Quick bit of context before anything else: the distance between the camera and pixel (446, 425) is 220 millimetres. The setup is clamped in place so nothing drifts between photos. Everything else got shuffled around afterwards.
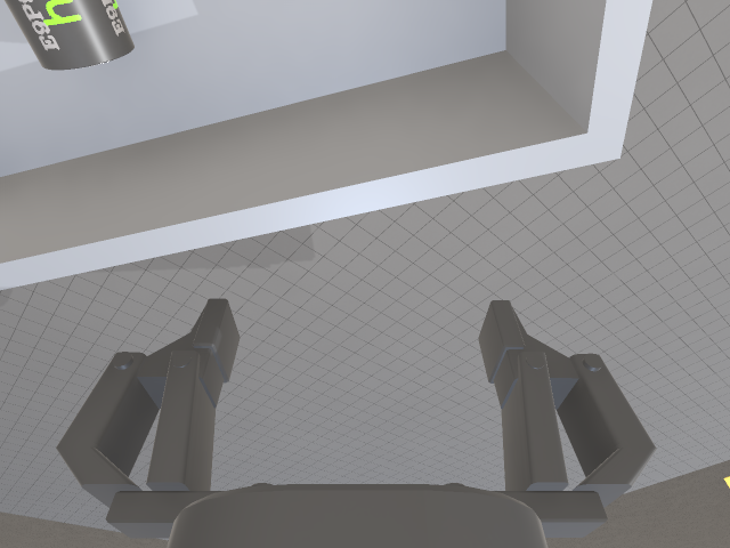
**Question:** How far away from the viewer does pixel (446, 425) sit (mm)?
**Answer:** 220

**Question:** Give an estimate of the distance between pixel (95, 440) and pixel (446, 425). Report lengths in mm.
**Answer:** 176

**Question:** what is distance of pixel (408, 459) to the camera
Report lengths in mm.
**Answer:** 247

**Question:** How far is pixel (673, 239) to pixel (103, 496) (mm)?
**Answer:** 171

